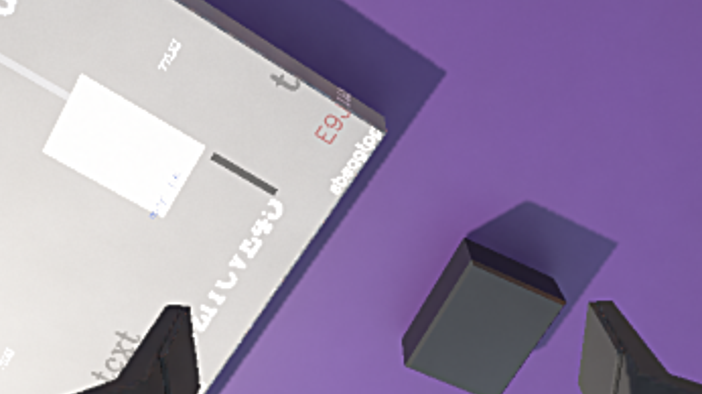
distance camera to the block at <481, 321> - 251 mm
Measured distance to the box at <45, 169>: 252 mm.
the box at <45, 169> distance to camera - 252 mm
